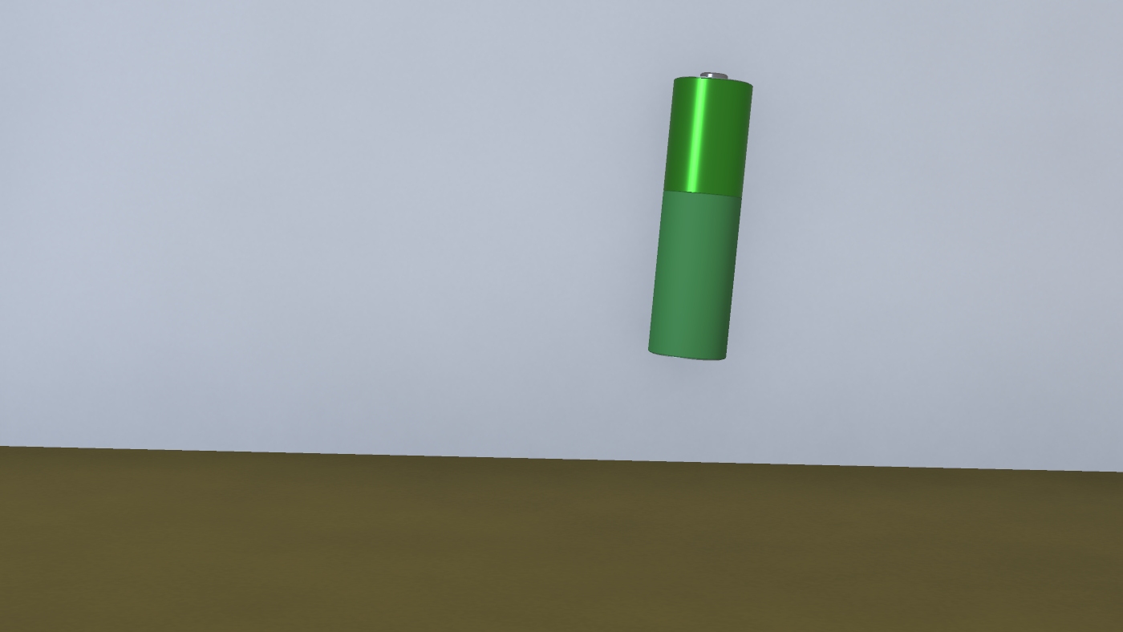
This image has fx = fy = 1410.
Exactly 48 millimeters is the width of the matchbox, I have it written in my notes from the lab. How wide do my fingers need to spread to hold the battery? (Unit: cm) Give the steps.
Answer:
Distance ≈ 25.3 cm
Edge pixels: (661, 212), (739, 219)
Apparent size = √((739 − 661)² + (219 − 212)²) = 78 px
Real size = distance × apparent size / focal length = 25.3 × 78 / 1410 = 1.4 cm
